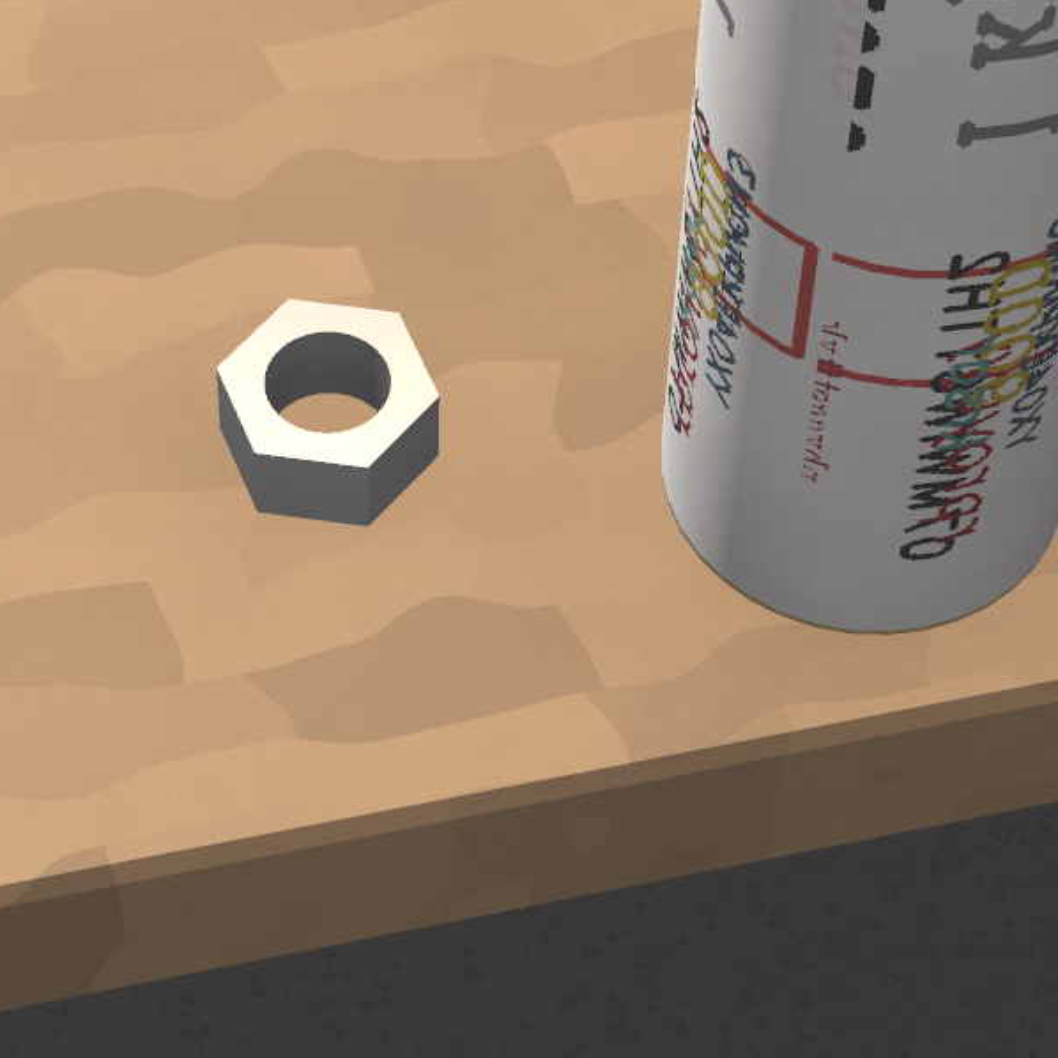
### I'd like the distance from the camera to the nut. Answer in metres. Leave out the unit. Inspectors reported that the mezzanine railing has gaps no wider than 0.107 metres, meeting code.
0.55

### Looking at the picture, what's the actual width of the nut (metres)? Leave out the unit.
0.029

